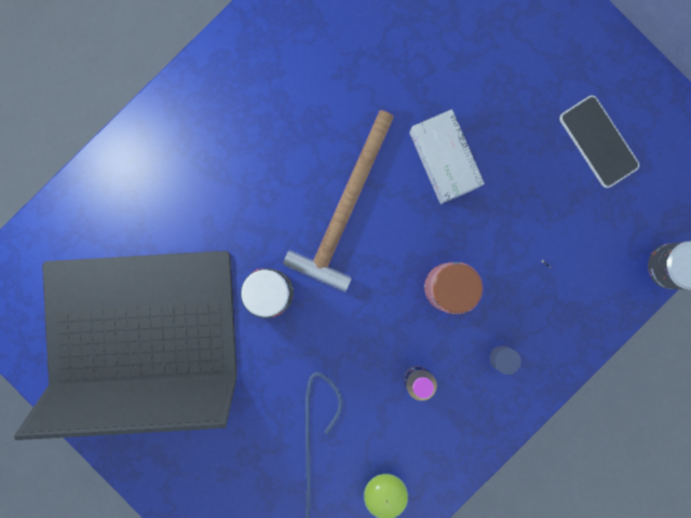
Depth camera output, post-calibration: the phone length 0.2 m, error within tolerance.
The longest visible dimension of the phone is 0.2 m.
